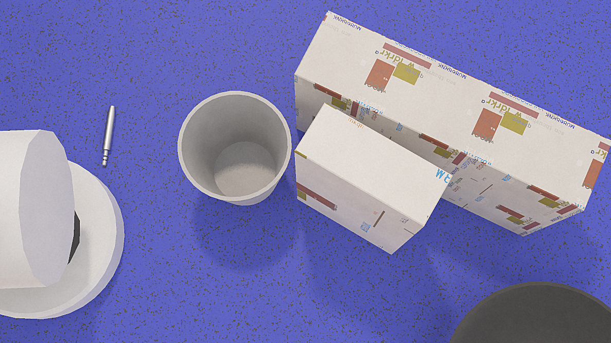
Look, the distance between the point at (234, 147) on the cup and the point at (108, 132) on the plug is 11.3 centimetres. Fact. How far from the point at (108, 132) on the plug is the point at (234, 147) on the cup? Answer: 11.3 centimetres
